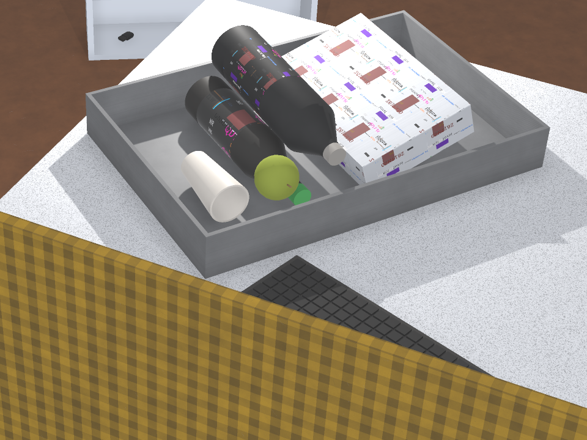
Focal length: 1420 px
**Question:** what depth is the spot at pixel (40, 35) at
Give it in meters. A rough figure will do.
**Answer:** 4.1m

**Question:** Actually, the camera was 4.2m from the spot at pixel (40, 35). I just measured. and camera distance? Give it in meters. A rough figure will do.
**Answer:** 4.2m

